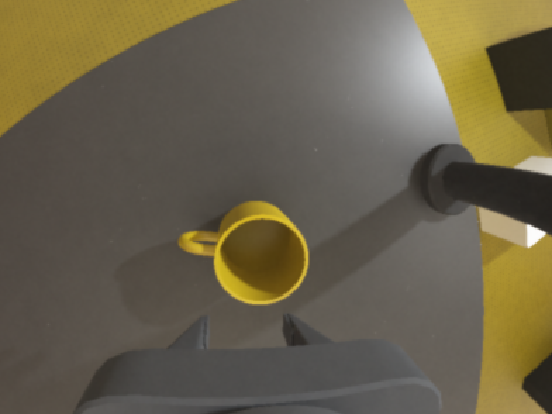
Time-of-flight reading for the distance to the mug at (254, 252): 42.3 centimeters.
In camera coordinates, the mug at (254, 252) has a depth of 42.3 centimeters.
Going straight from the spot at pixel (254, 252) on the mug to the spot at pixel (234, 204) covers 7.3 centimeters.
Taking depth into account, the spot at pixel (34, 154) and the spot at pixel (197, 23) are 31.3 centimeters apart.
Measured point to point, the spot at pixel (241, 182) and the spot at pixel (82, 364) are 43.5 centimeters apart.
